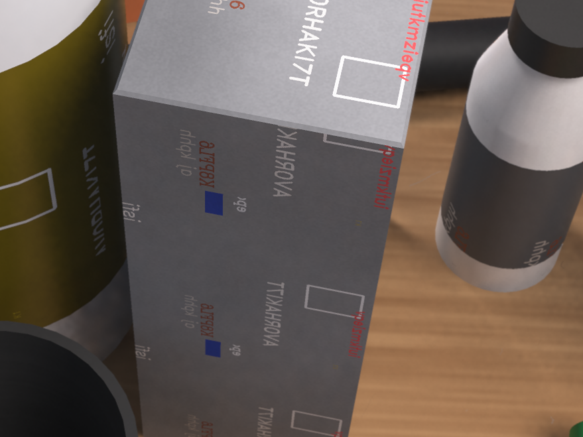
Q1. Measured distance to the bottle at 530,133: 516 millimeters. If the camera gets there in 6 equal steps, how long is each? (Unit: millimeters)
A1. 86 millimetres.

